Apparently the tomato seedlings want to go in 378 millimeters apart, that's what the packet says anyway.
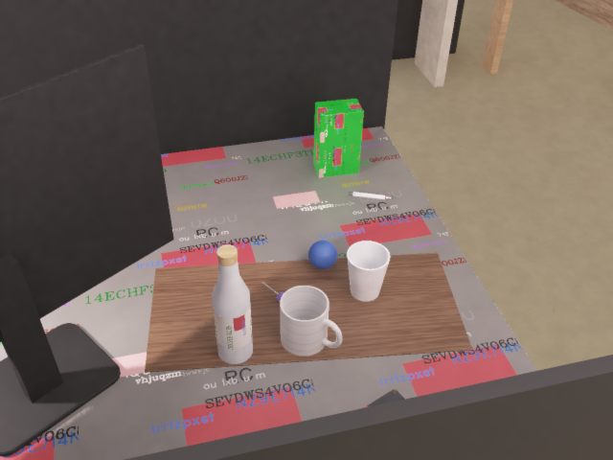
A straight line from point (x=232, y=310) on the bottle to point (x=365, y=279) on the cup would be 271 millimeters long.
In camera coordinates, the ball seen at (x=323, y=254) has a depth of 1254 millimeters.
